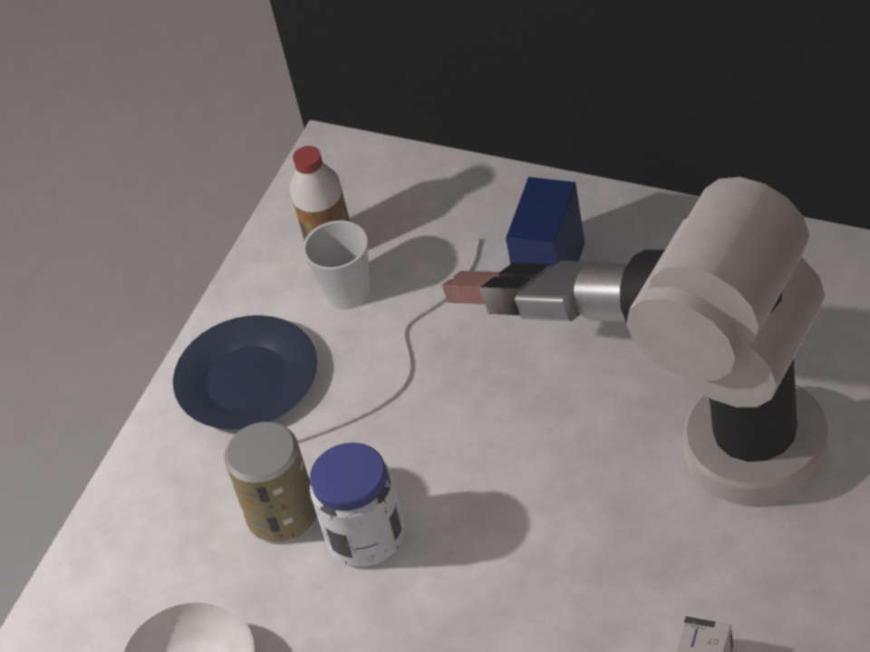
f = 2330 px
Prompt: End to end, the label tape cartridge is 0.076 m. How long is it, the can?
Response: 0.13 m end to end.

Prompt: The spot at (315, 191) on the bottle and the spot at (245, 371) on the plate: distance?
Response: approx 0.21 m

